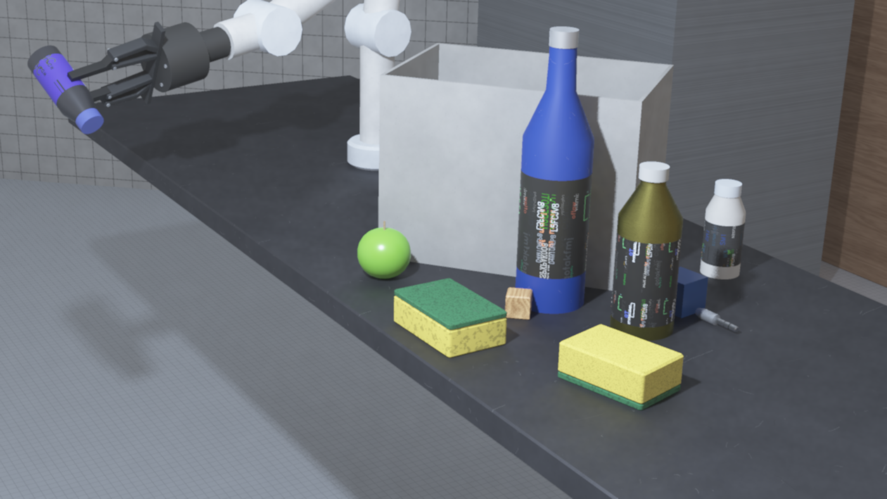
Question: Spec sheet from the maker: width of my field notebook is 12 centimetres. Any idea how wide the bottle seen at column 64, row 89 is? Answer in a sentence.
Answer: The span of the bottle seen at column 64, row 89 from edge to edge is 4 centimetres.

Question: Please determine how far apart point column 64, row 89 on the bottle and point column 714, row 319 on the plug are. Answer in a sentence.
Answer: The segment joining point column 64, row 89 on the bottle and point column 714, row 319 on the plug has a length of 80 centimetres.

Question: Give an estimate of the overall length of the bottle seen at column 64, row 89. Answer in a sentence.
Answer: The overall length of the bottle seen at column 64, row 89 works out to 12 centimetres.

